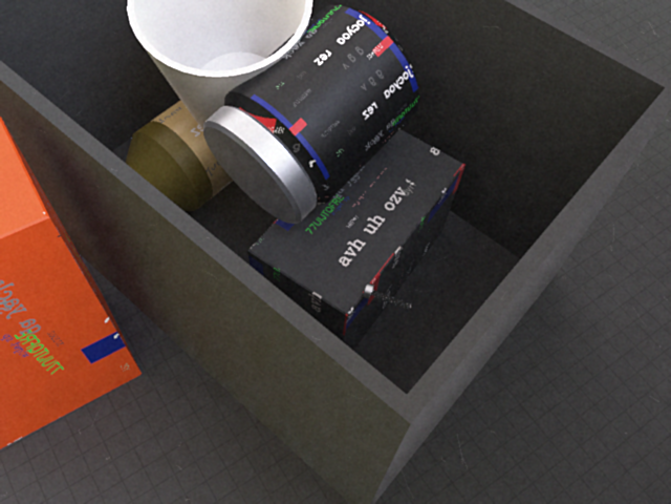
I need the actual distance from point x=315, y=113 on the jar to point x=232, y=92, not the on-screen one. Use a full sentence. The Euclidean distance from point x=315, y=113 on the jar to point x=232, y=92 measures 4.5 cm.
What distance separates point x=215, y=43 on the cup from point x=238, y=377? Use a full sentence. The Euclidean distance from point x=215, y=43 on the cup to point x=238, y=377 measures 20.4 cm.
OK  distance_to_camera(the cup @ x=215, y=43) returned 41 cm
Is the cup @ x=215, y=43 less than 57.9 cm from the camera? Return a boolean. True
